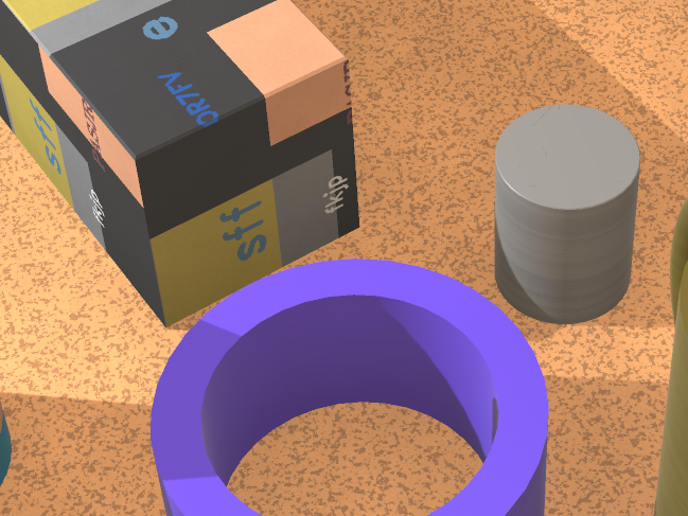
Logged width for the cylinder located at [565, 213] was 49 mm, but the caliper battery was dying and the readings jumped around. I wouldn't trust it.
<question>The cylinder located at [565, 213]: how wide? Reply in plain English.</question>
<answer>Width-wise, the cylinder located at [565, 213] comes in at 40 mm.</answer>
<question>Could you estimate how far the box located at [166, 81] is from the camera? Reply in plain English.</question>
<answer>The range from the camera to the box located at [166, 81] is 558 mm.</answer>
